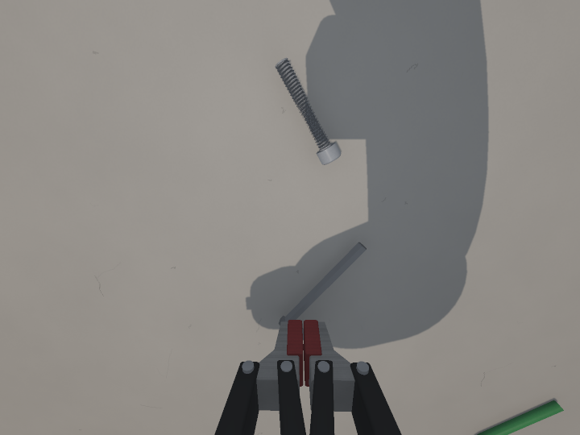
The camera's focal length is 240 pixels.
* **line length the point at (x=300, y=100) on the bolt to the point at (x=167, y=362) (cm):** 16.9
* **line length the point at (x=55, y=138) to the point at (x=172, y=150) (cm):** 5.1
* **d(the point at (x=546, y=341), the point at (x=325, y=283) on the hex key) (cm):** 14.5
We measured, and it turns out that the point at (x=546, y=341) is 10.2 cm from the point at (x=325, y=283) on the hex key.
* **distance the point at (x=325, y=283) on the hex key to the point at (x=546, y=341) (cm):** 10.2
